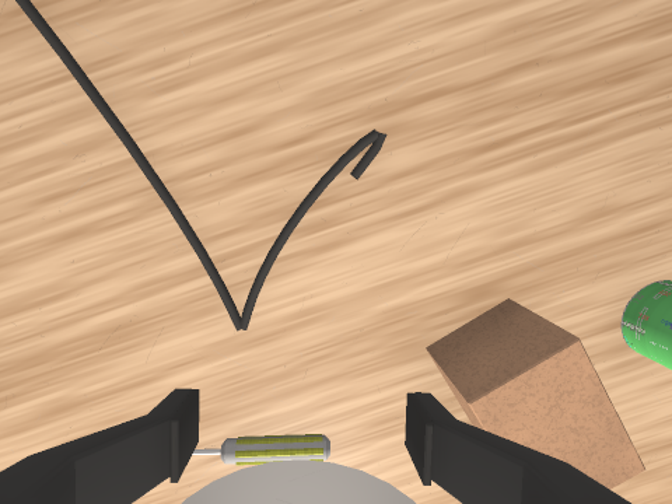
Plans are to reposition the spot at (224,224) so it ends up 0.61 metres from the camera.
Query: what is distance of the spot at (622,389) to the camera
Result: 0.277 metres
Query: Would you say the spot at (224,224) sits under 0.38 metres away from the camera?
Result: Yep
